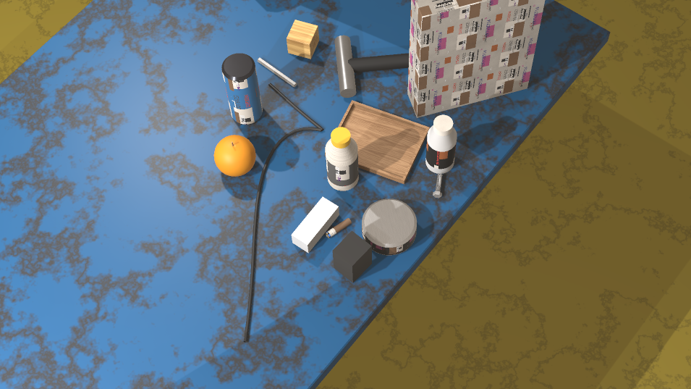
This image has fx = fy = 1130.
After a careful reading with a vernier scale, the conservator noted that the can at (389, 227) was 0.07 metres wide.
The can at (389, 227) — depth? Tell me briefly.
1.46 metres from the camera.
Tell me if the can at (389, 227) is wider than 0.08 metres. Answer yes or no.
no
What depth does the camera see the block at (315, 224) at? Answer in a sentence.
The depth is 1.47 metres.
